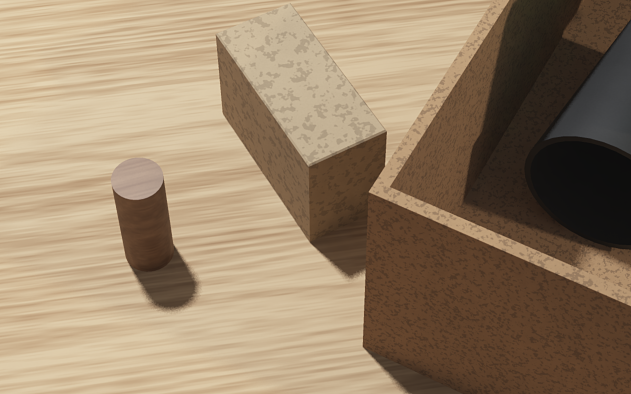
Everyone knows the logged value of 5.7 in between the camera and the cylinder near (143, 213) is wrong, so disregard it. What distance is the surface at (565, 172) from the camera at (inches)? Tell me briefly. The range from the camera to the surface at (565, 172) is 28.5 in.
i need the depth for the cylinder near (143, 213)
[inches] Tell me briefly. The distance between the lens and the cylinder near (143, 213) is 26.6 in.
